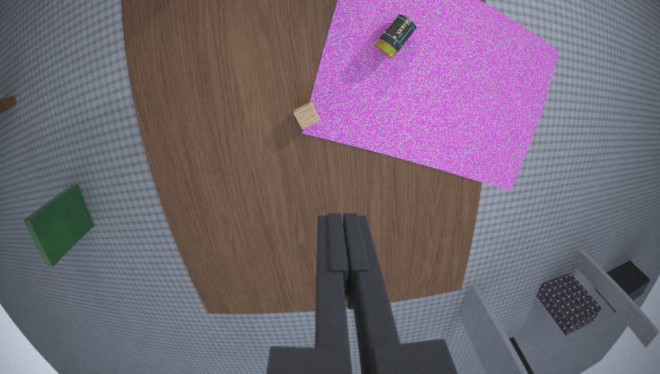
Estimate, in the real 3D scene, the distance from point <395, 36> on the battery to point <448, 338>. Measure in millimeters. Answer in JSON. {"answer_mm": 1957}
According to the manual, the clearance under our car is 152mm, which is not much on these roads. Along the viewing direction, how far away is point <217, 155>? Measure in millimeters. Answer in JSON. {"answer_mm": 439}
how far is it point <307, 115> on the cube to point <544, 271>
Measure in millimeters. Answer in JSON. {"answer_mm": 1944}
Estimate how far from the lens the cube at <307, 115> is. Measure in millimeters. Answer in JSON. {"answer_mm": 392}
